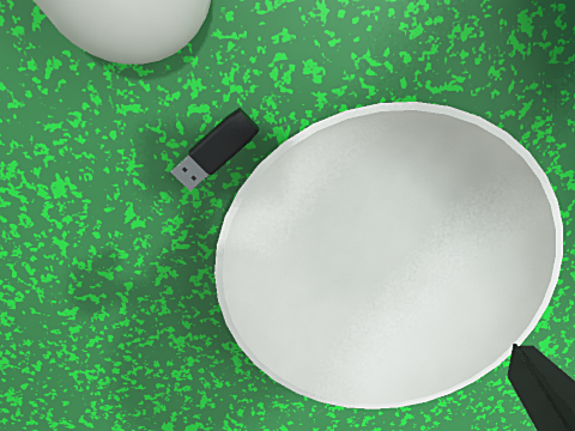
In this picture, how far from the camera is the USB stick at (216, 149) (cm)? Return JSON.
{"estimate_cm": 21.7}
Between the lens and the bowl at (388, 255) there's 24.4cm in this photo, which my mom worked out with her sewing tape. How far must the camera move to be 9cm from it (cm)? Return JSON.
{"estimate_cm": 15.4}
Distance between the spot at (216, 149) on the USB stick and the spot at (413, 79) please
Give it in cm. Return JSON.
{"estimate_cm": 9}
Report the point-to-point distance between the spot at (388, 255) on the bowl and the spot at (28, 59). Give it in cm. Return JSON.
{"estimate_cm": 17.8}
